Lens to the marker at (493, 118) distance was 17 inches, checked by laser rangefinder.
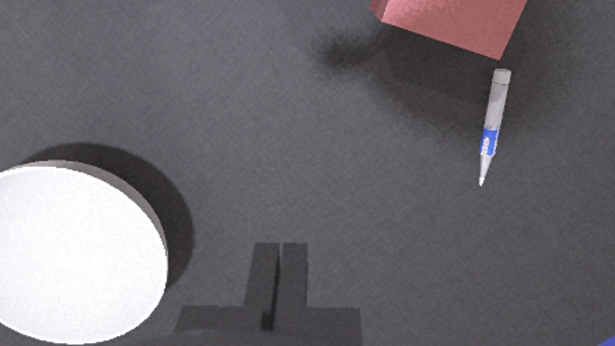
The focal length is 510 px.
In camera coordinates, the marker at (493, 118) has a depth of 17 inches.
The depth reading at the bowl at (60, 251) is 19.2 inches.
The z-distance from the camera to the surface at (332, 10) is 15.8 inches.
